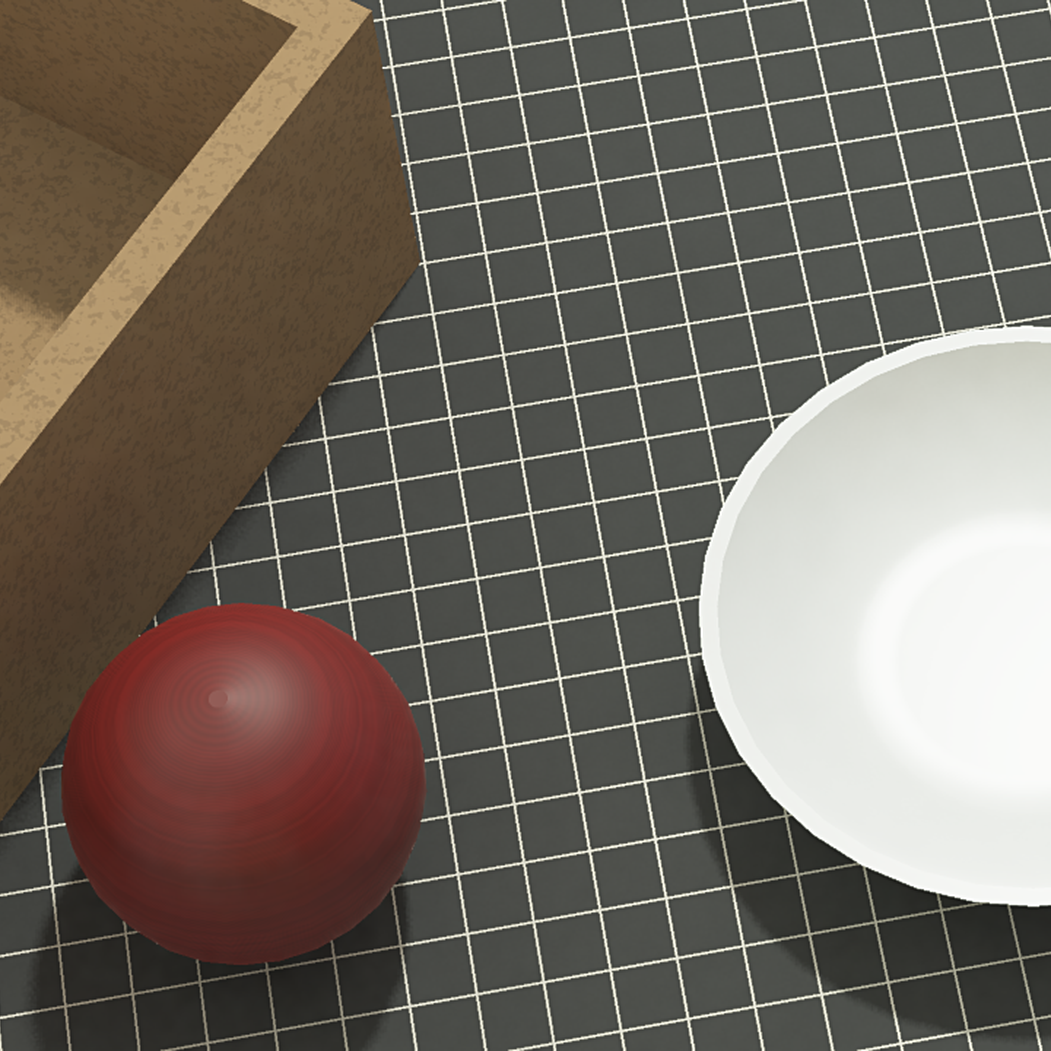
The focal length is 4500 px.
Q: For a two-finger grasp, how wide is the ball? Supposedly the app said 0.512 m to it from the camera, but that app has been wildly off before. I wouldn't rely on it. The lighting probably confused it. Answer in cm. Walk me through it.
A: Depth: about 70.9 cm
Opposite edges: (115, 912), (371, 656)
Span in the image = sqrt((371 - 115)^2 + (912 - 656)^2) = 362 px
Actual span = depth * span in the image / focal length = 70.9 * 362 / 4500 = 5.7 cm
